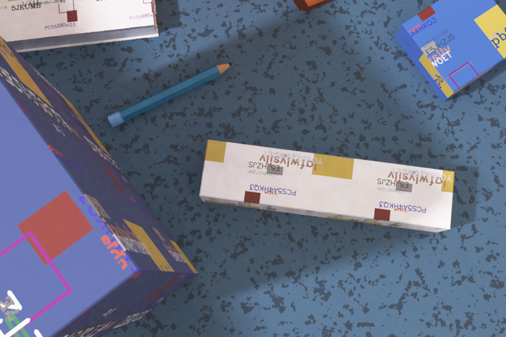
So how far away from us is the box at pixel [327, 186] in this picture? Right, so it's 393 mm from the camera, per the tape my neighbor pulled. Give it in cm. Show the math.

Distance from the camera = 39.3 cm (your figure)
No estimate is needed, so the answer is 39.3 cm.
